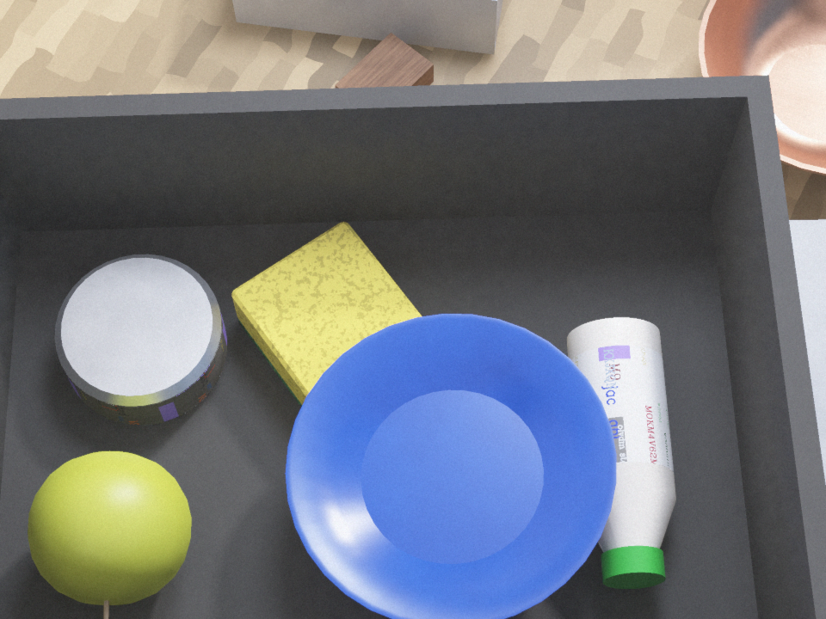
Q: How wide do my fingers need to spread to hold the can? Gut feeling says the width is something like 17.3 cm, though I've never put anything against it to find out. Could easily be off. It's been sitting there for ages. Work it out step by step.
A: Distance from the camera ~ 84.5 cm
Edges: (63, 369), (219, 310)
Size in the image = sqrt((219 - 63)**2 + (369 - 310)**2) = 167 px
Focal length ~ 1670 px
True size = distance from the camera * size in the image / focal length = 84.5 * 167 / 1670 = 8.4 cm
